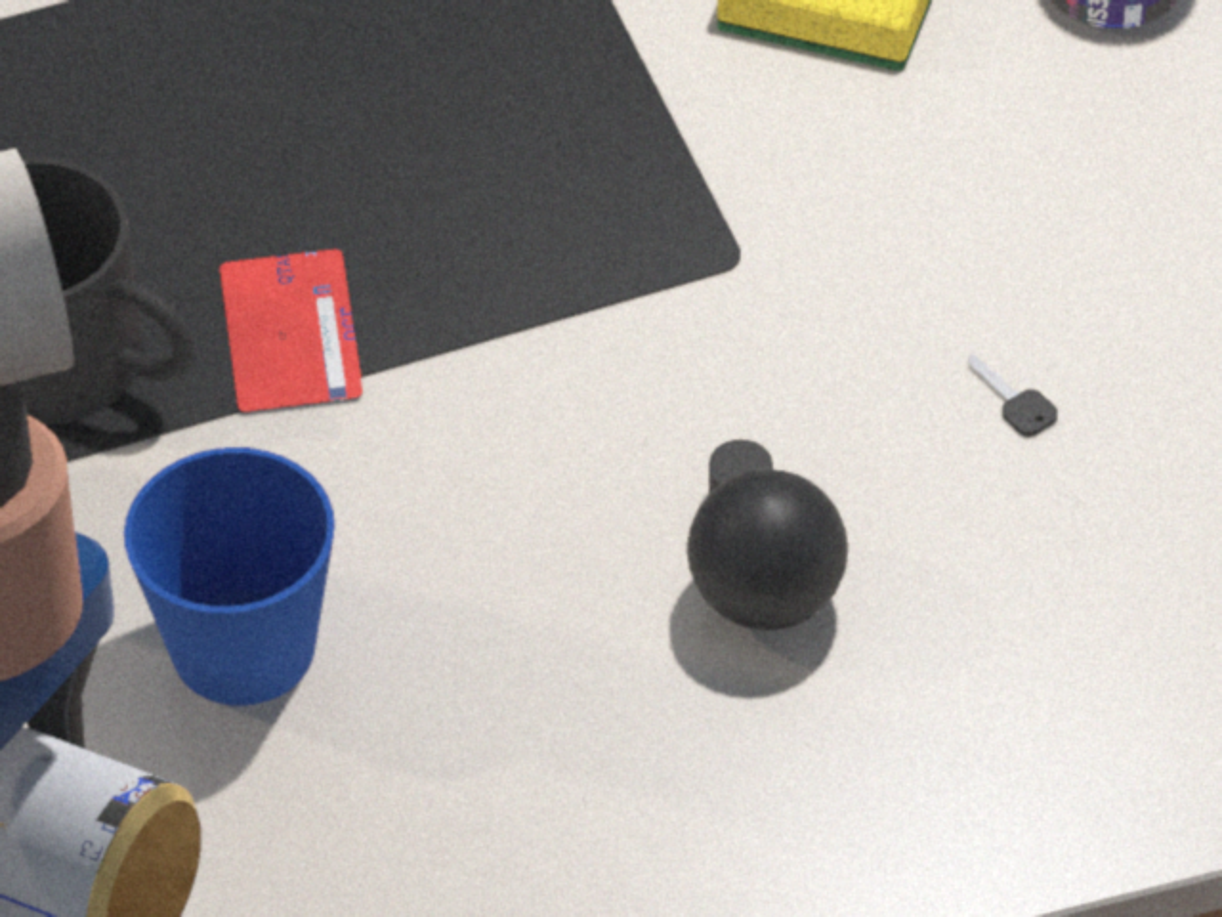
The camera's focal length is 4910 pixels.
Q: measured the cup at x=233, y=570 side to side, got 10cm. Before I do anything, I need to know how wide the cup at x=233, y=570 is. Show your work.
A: Actual size ≈ 10.0 cm (from the question)
No estimate is needed, so the answer is 10.0 cm.
